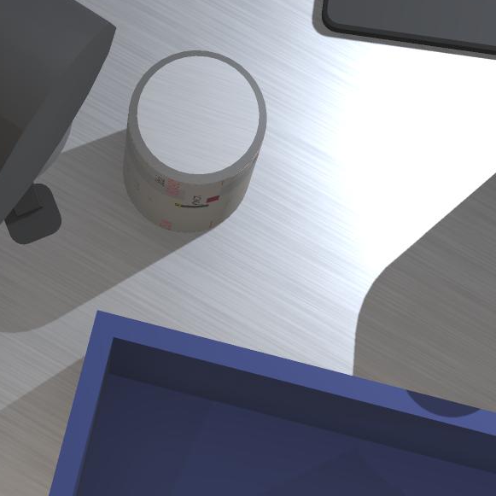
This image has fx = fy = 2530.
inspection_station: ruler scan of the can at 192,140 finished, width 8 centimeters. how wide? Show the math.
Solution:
Real span = 8.0 cm (as stated)
No estimate is needed, so the answer is 8.0 cm.
